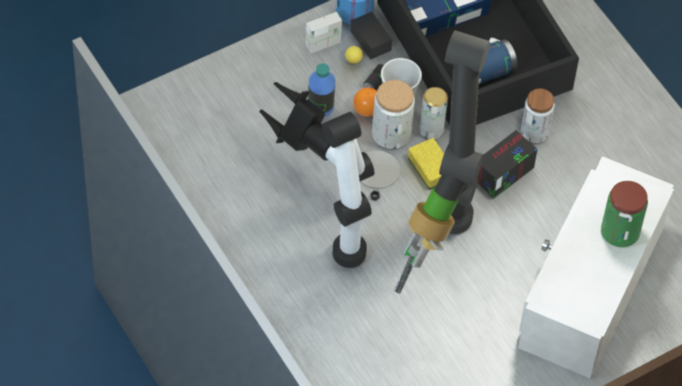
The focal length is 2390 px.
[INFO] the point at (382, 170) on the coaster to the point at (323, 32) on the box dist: 0.36 metres
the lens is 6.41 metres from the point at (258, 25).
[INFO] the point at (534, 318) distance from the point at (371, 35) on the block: 0.86 metres
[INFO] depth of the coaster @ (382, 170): 5.25 metres
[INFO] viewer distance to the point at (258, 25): 6.41 metres
